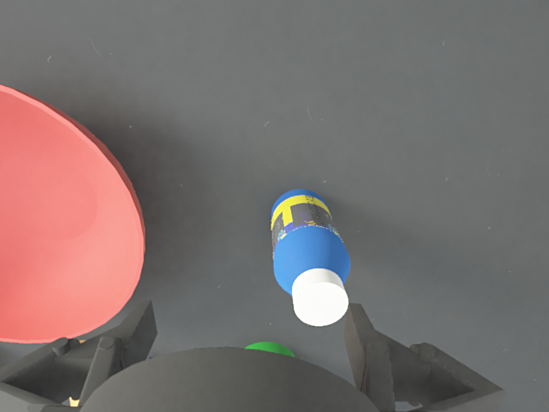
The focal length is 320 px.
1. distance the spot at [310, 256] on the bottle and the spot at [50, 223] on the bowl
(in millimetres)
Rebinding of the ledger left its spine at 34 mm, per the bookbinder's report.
~231 mm
